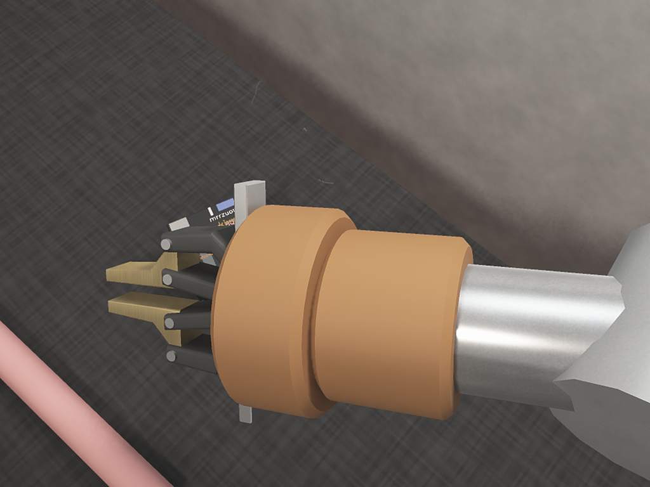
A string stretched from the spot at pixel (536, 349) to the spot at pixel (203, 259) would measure 260 mm.
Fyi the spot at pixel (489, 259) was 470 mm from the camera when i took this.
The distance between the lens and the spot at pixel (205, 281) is 254 mm.
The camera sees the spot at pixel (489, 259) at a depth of 470 mm.
